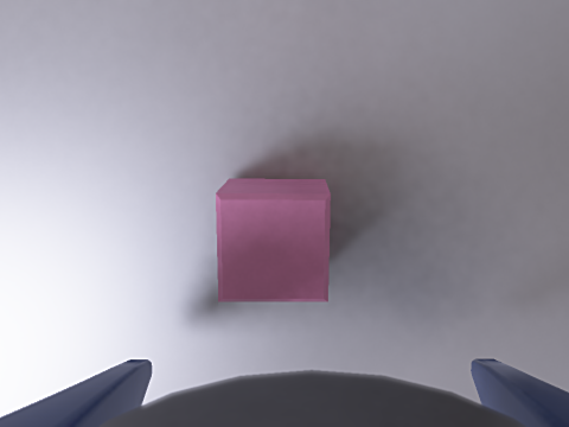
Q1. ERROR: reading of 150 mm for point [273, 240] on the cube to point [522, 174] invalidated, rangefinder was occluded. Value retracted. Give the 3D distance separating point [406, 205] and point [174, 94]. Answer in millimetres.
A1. 63 mm.

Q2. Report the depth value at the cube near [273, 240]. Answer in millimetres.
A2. 105 mm.

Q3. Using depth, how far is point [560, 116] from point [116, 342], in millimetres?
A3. 126 mm.

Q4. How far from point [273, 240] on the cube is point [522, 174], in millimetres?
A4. 66 mm.

